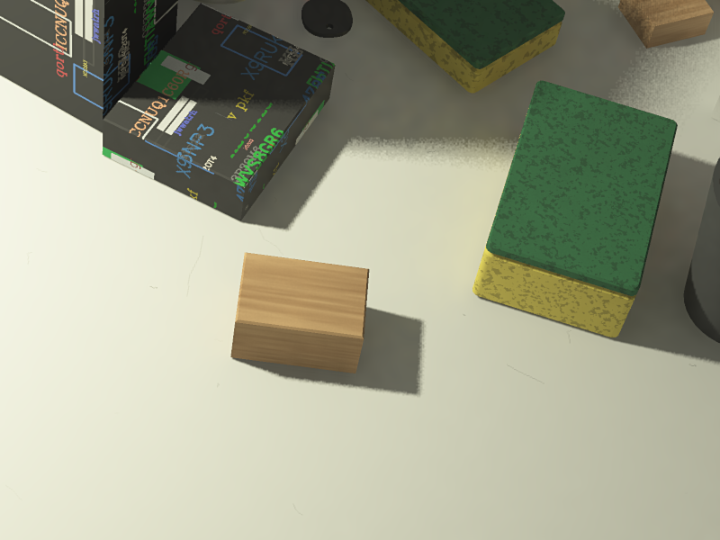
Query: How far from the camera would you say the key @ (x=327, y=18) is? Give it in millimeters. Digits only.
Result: 885
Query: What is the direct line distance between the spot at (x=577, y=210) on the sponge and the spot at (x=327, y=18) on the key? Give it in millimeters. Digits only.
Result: 188
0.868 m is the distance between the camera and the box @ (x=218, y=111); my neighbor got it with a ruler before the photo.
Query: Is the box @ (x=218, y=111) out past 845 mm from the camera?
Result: Yes.
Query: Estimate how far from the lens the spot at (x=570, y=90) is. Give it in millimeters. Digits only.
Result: 889
